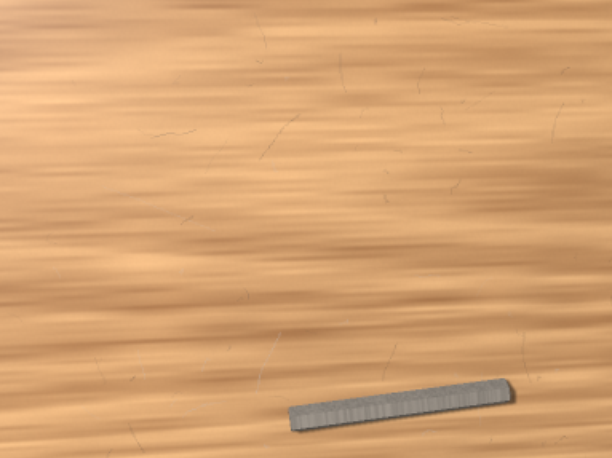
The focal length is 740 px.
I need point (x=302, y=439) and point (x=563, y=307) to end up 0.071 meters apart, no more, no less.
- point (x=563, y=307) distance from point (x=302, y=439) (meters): 0.082
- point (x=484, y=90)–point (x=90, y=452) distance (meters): 0.145
